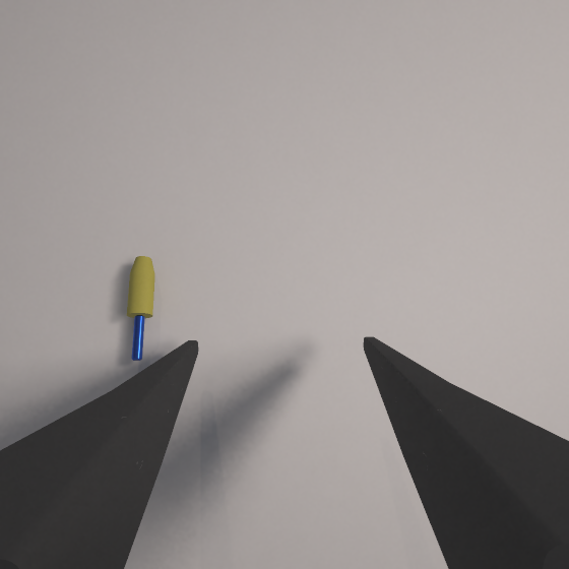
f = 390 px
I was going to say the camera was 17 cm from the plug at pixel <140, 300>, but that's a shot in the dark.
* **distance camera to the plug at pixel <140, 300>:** 16 cm
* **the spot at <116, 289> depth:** 16 cm
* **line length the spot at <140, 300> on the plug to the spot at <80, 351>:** 3 cm
